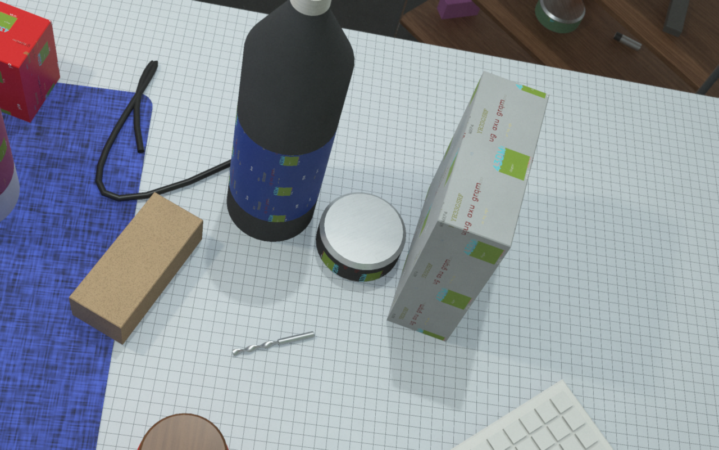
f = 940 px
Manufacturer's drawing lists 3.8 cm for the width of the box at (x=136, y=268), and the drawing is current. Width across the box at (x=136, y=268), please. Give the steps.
Real span: about 3.8 cm, as given
There's nothing to calculate: the width is 3.8 cm.
